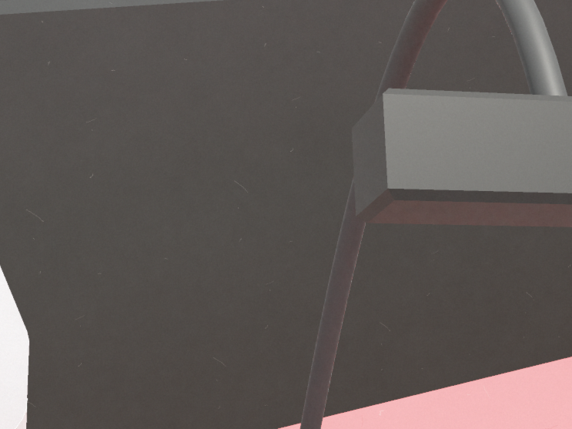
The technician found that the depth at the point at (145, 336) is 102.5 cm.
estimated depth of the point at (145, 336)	102.5 cm
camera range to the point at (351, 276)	57.3 cm
